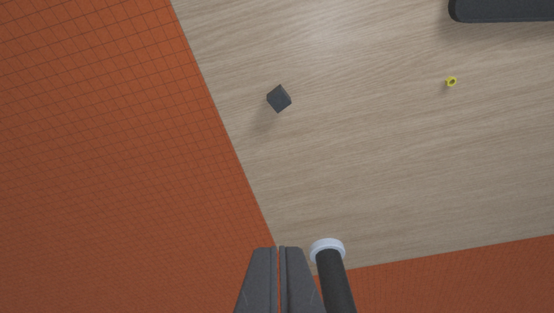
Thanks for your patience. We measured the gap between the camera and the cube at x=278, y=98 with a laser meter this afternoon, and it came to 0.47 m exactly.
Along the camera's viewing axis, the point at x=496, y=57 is 0.48 m out.
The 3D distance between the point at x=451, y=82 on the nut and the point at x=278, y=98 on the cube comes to 0.38 m.
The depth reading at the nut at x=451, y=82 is 0.5 m.
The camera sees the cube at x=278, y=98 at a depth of 0.47 m.
